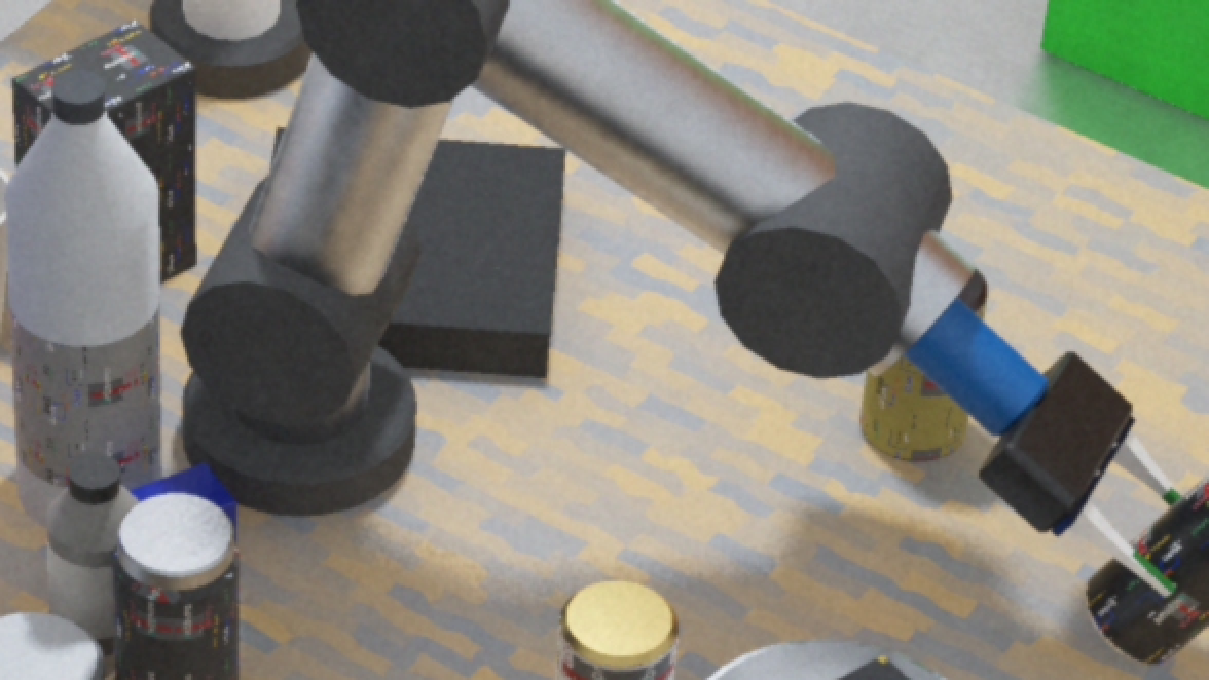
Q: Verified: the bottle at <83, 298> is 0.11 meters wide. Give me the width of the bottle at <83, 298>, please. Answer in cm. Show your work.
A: True size ≈ 11.0 cm (your figure)
Answer: 11.0 cm
